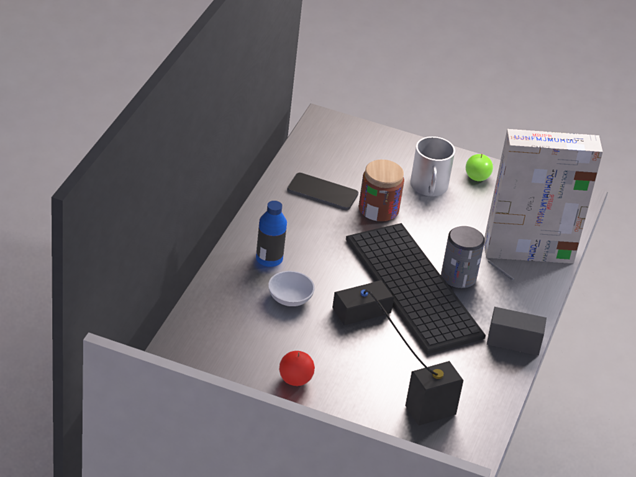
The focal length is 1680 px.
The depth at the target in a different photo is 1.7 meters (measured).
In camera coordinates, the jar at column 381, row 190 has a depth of 3.5 meters.
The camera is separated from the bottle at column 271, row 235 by 3.3 meters.
